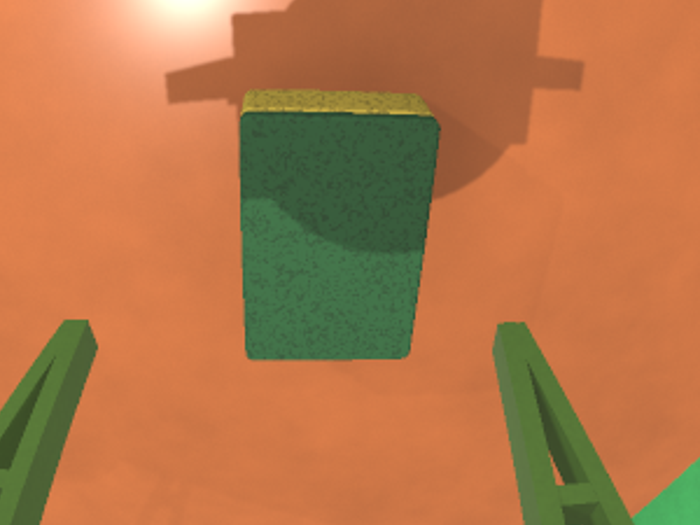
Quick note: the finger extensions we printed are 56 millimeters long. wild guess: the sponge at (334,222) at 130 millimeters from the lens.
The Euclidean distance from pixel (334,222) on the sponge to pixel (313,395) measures 101 millimeters.
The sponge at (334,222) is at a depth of 188 millimeters.
